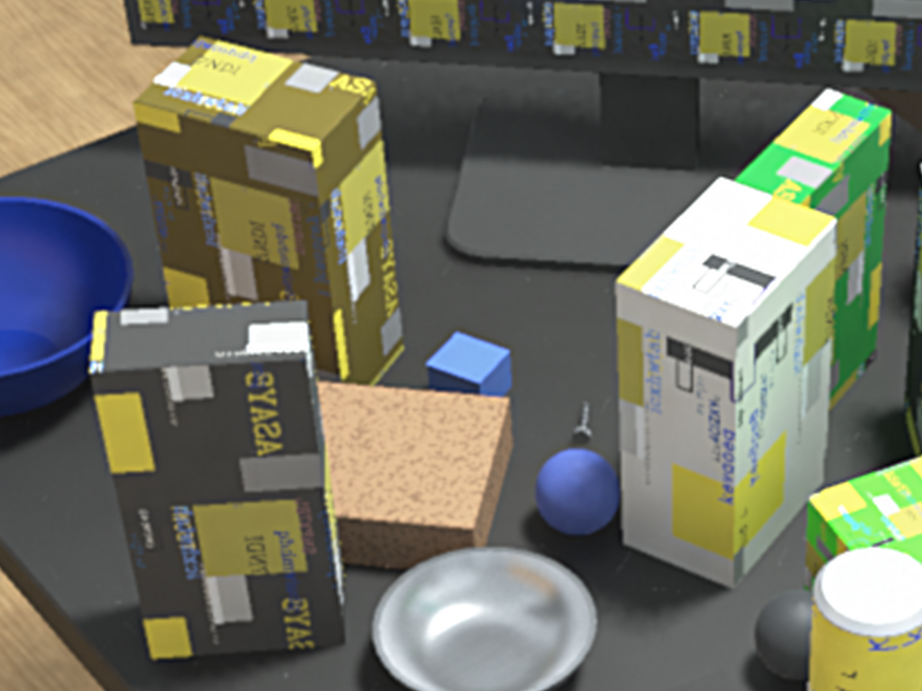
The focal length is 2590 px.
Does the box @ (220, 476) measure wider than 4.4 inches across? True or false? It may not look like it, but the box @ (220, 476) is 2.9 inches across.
False.
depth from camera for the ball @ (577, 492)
39.4 inches.
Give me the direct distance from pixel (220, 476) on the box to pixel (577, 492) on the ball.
5.8 inches.
